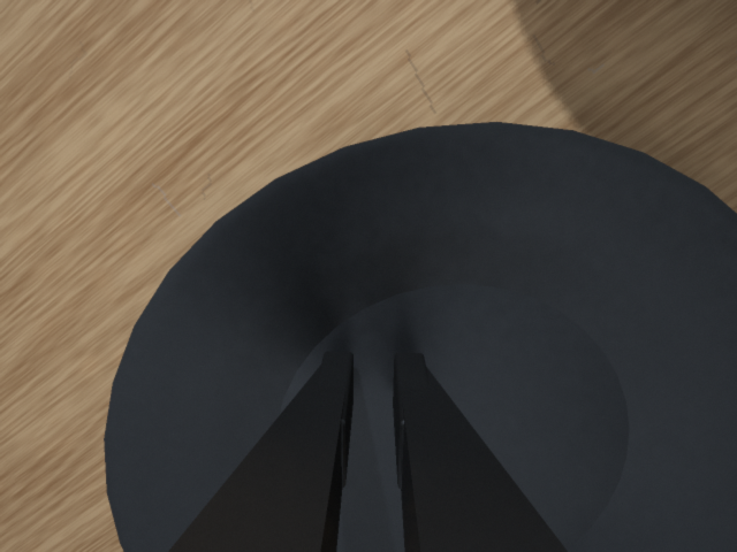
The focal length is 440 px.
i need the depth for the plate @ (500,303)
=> 4.9 inches.
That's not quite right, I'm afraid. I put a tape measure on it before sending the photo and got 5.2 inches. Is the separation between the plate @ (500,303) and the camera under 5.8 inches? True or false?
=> True.
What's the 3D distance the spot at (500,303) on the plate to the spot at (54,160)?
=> 5.4 inches.
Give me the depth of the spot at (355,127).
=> 4.9 inches.
